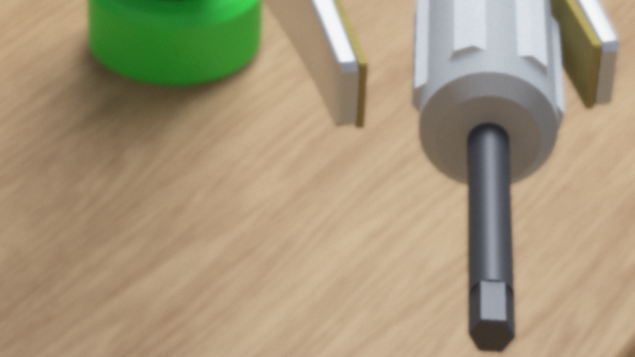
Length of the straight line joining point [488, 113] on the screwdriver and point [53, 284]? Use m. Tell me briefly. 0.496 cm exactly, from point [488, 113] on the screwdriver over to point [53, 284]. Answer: Roughly 0.496m. The 0.496 cm figure must have the wrong number or unit.
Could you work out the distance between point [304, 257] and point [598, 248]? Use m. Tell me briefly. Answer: Around 0.113m.
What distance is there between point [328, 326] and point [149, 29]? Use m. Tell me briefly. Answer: That's roughly 0.174m.
